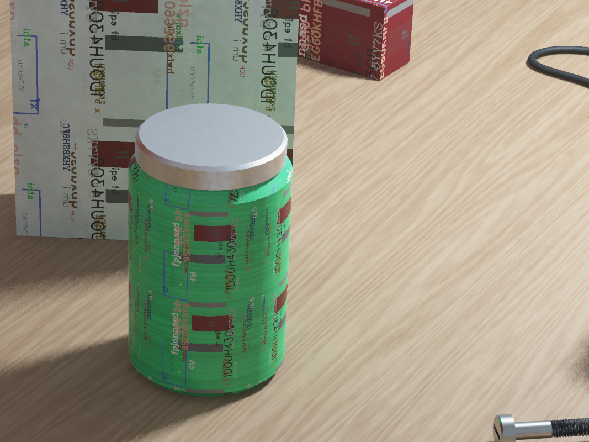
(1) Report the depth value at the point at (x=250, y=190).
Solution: Approximately 1075 mm
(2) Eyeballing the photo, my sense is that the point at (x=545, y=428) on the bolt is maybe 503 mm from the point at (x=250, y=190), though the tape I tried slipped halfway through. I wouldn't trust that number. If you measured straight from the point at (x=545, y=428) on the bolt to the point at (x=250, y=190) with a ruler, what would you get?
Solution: Approximately 204 mm
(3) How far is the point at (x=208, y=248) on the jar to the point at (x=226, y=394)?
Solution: Approximately 96 mm
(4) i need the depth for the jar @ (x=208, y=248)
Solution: Approximately 1080 mm
